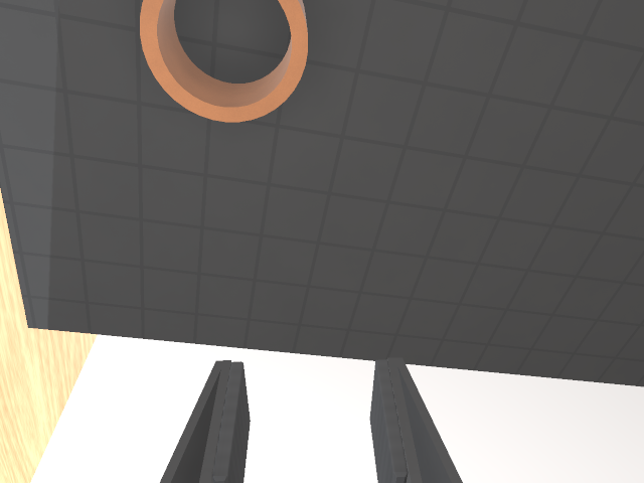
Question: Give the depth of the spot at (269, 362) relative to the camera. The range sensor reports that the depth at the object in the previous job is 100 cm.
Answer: 75.3 cm

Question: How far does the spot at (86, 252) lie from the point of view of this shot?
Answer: 41.5 cm

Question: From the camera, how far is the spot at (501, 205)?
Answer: 40.9 cm

